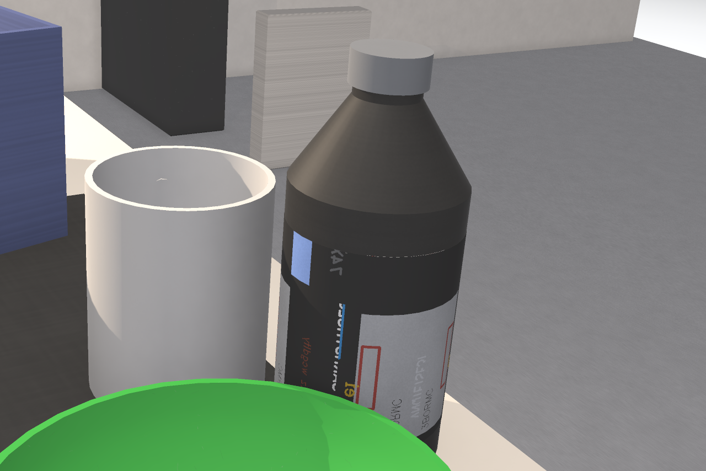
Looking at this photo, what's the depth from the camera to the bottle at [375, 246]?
about 36.1 centimetres
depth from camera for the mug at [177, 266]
about 40 centimetres
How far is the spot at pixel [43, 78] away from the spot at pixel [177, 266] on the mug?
about 20.1 centimetres
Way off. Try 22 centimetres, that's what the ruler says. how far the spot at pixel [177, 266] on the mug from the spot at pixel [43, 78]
22 centimetres
